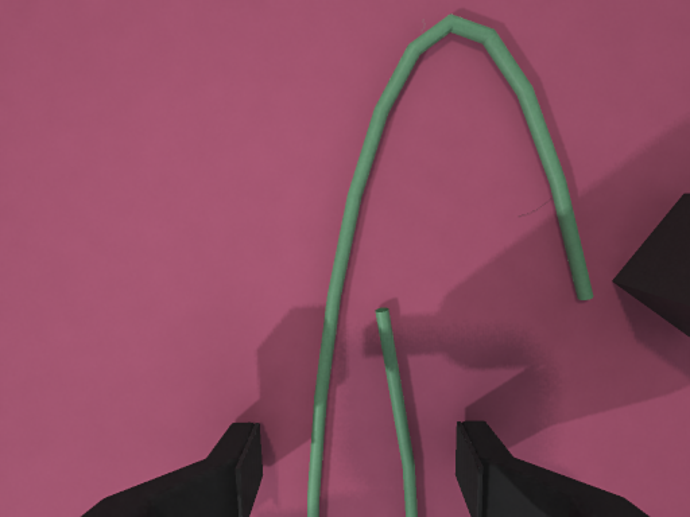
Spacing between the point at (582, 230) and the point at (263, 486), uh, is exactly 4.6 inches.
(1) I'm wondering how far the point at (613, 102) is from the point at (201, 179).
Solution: 4.2 inches
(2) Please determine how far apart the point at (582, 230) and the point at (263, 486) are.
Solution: 4.6 inches
